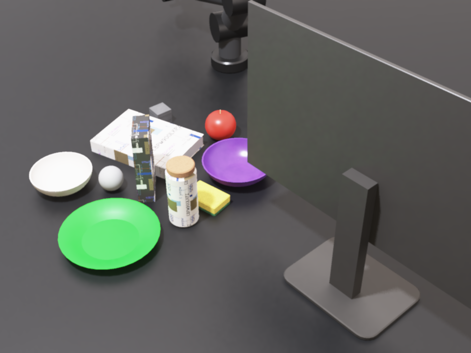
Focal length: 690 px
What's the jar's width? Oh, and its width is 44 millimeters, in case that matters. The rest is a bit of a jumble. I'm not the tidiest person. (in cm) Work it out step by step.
Physical size = 4.4 cm, as given
Answer: 4.4 cm
